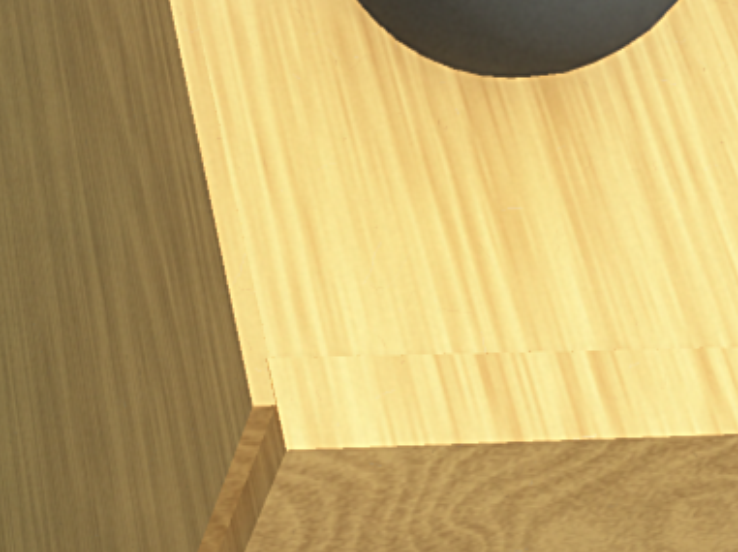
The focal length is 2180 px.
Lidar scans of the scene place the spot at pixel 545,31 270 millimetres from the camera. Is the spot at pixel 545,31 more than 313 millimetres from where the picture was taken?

No.

